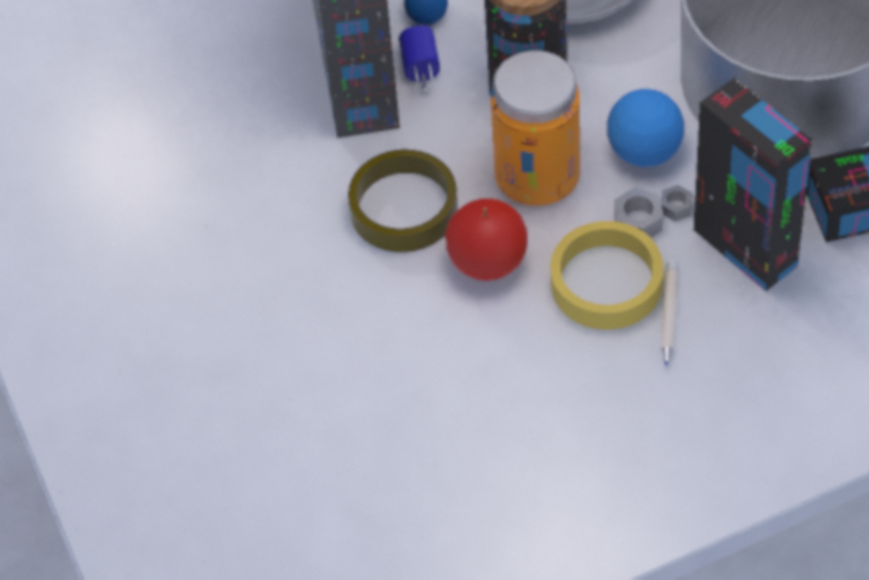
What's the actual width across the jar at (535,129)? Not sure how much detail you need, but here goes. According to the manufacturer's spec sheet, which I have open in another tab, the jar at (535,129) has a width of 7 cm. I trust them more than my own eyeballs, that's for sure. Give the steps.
Physical size ≈ 7.0 cm (as stated)
No estimate is needed, so the answer is 7.0 cm.
